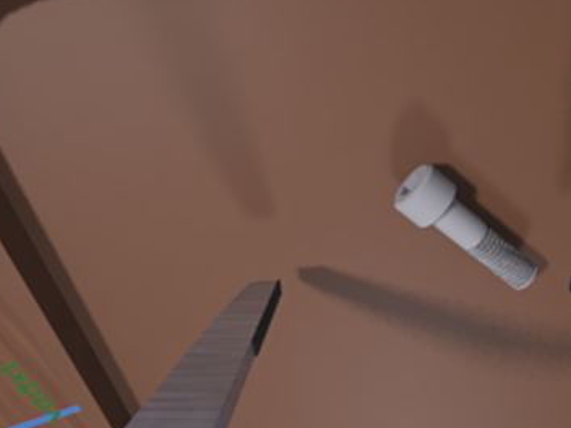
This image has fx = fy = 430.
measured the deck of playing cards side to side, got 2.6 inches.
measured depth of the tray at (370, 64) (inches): 4.4
